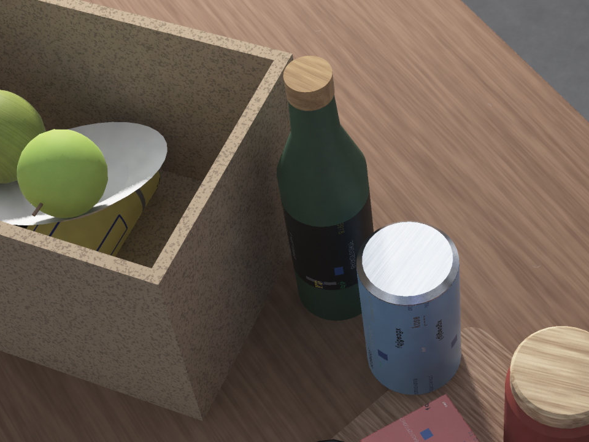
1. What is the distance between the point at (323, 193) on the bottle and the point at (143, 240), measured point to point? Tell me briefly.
Somewhere around 22.2 cm.
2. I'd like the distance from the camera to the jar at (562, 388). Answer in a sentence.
The camera is 80.7 cm from the jar at (562, 388).
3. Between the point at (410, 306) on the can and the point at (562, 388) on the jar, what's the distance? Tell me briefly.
Roughly 11.5 cm.
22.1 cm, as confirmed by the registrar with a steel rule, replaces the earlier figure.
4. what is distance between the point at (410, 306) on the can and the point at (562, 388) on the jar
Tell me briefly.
22.1 cm
